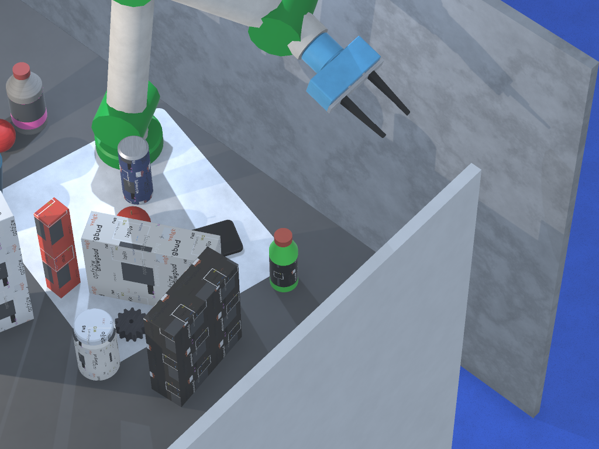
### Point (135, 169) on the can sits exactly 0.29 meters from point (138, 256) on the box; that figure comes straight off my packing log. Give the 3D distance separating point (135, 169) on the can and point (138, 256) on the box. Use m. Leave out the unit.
0.29

